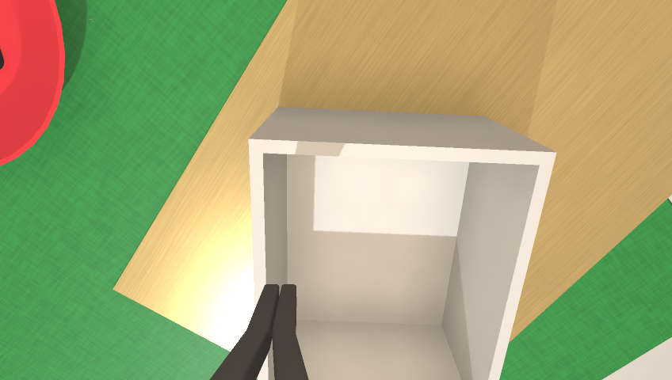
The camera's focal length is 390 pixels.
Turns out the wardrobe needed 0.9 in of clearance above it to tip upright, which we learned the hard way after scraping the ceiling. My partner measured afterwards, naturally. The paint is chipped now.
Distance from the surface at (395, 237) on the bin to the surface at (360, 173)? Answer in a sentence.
I get 2.2 in.
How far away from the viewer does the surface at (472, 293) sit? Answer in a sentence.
Its depth is about 9.7 in.
